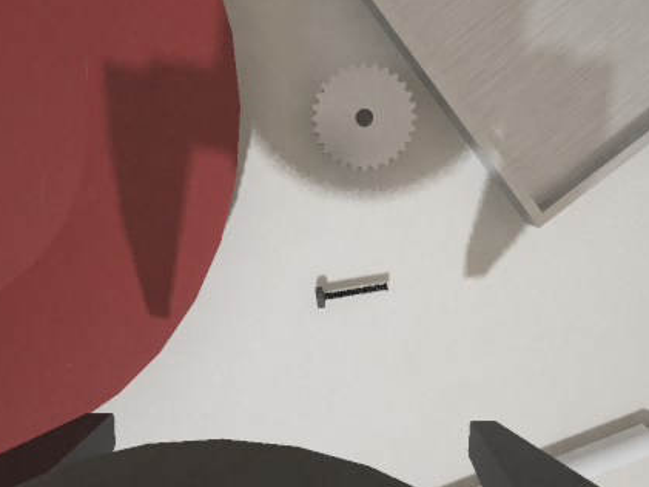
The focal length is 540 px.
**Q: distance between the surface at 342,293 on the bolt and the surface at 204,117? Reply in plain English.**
Somewhere around 0.07 m.

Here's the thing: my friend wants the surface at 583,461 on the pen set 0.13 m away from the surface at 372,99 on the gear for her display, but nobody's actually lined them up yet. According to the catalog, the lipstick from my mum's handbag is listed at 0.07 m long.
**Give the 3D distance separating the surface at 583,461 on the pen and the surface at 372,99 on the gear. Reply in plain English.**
approx 0.14 m

